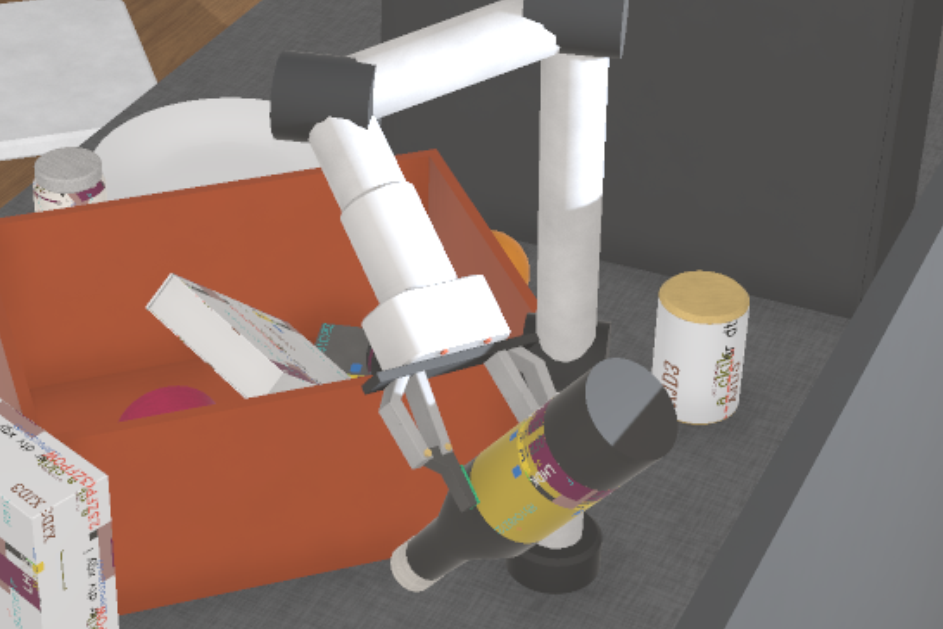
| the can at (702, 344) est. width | 71 mm |
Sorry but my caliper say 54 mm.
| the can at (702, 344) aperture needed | 54 mm |
